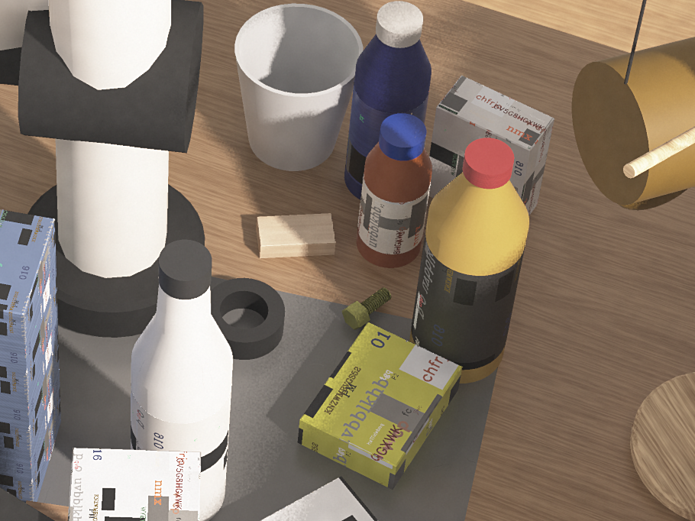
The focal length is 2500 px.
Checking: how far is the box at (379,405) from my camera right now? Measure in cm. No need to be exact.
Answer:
About 159 centimeters from the camera.
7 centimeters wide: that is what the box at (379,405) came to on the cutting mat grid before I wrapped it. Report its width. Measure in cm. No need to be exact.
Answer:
7 centimeters wide.
